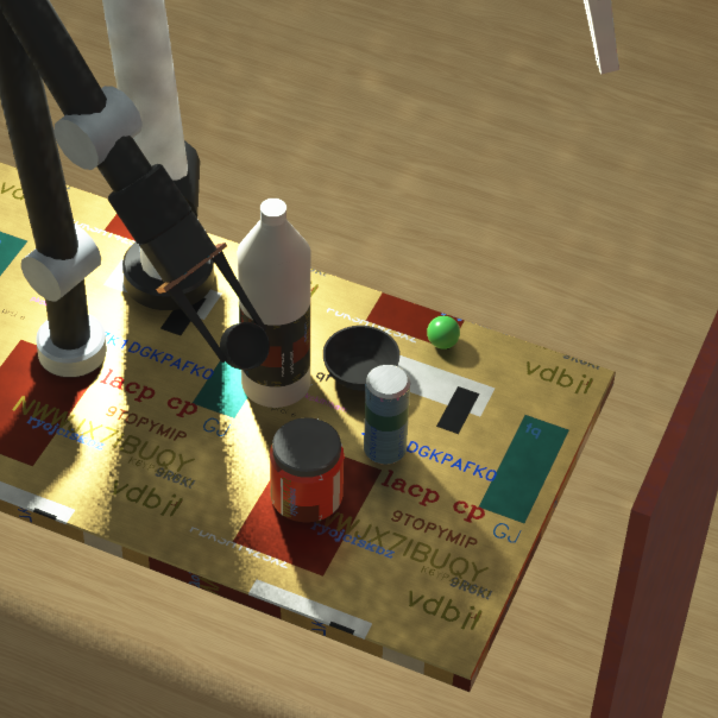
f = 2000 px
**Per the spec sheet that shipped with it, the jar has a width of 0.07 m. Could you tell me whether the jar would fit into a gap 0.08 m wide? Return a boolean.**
true

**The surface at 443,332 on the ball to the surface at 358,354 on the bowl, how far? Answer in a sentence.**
As the crow flies, the surface at 443,332 on the ball to the surface at 358,354 on the bowl is 0.09 m.

